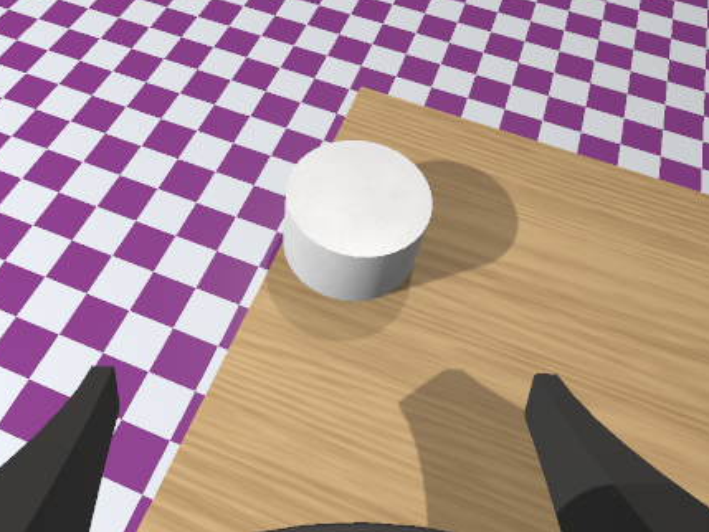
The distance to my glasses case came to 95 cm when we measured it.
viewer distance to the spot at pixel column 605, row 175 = 29.3 cm
